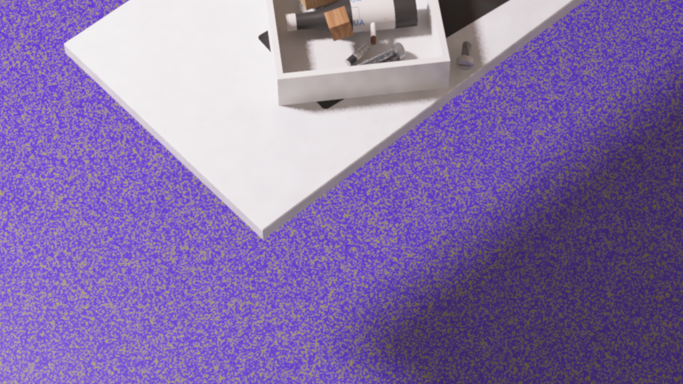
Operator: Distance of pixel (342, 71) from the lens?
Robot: 3.56 meters
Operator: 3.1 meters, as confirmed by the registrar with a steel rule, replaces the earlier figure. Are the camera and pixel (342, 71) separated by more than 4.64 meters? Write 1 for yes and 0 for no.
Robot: 0
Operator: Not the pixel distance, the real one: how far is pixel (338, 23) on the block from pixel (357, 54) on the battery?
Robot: 0.07 meters
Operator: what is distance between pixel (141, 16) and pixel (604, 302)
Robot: 1.08 meters
